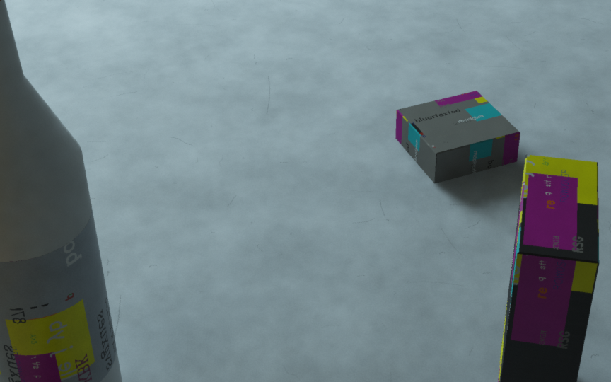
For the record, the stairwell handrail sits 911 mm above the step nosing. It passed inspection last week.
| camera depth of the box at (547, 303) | 542 mm. |
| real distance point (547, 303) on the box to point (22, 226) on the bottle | 274 mm. |
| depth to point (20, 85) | 523 mm. |
